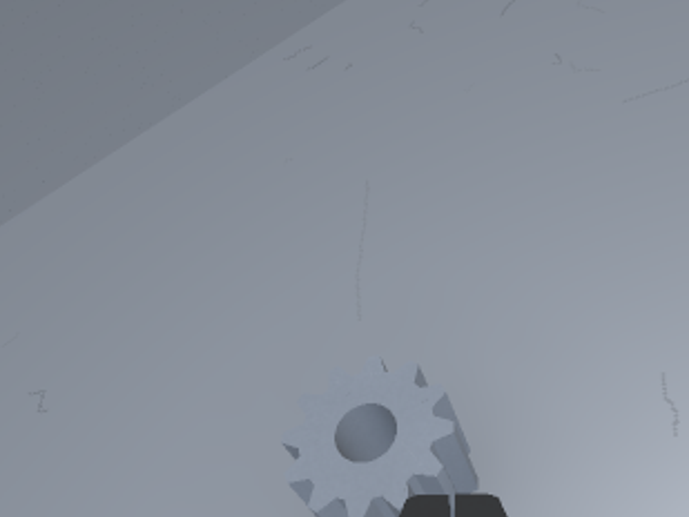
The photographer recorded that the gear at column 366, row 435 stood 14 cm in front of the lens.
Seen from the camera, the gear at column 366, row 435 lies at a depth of 14 cm.
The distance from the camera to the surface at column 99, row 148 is 170.9 cm.
